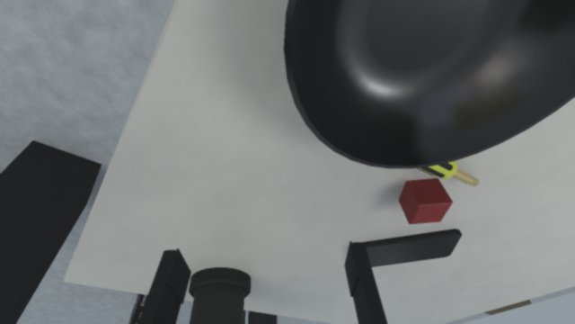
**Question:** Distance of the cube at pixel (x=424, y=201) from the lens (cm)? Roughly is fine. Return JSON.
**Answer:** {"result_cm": 24}

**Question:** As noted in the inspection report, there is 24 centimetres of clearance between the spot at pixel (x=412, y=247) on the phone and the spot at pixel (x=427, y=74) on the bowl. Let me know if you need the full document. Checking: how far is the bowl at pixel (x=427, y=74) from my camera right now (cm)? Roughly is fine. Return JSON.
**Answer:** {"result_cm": 17}

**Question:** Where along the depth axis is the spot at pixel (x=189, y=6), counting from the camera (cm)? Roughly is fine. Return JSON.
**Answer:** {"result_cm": 14}

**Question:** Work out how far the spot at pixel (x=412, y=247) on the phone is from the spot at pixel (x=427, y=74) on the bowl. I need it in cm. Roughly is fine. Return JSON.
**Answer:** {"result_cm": 24}

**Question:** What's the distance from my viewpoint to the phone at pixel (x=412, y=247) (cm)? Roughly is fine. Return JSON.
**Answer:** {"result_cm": 33}

